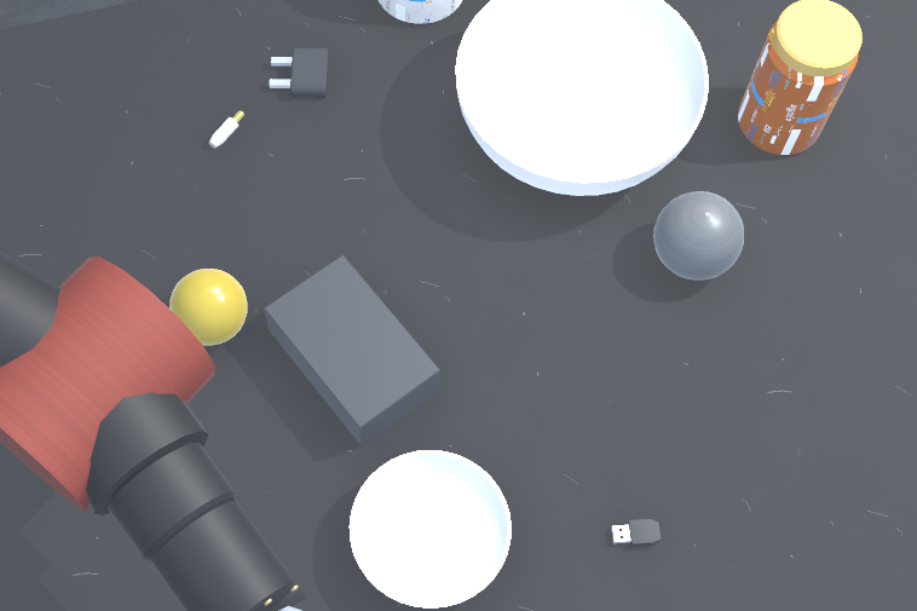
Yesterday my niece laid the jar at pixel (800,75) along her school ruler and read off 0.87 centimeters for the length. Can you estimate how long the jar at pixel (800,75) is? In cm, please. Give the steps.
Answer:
0.87 centimeters can't be right, so I'll go by the picture.
Depth ≈ 100.5 cm
Endpoints: (762, 149), (835, 3)
Apparent span = √((835 − 762)² + (149 − 3)²) = 163 px
Focal length ≈ 1320 px
Physical span = depth × apparent span ÷ focal length = 100.5 × 163 ÷ 1320 = 12.4 cm
